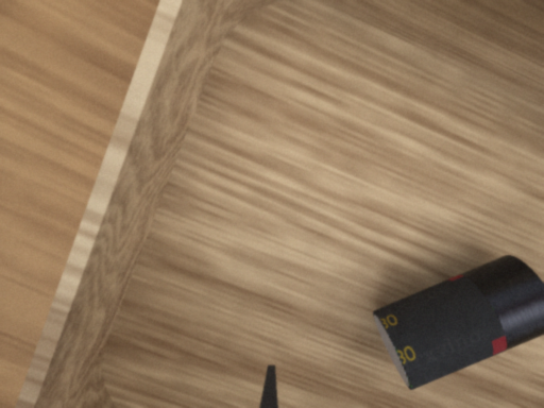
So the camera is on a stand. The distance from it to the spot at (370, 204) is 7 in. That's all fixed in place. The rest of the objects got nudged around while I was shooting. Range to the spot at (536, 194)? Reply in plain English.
The depth of the spot at (536, 194) is 7 in.

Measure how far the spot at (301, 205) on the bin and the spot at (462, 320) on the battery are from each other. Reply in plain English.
A straight line from the spot at (301, 205) on the bin to the spot at (462, 320) on the battery would be 3 in long.

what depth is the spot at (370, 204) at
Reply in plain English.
The depth of the spot at (370, 204) is 7 in.

